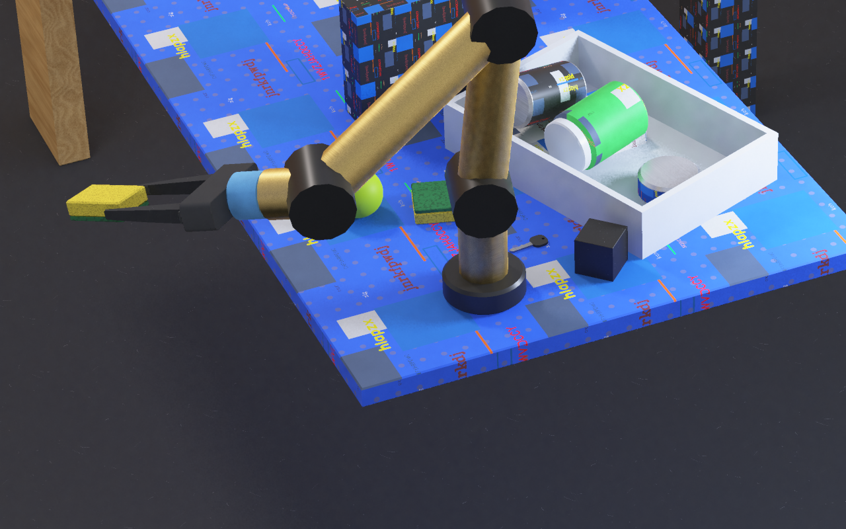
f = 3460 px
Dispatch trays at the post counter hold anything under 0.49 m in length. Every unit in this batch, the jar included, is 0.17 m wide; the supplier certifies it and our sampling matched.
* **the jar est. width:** 0.17 m
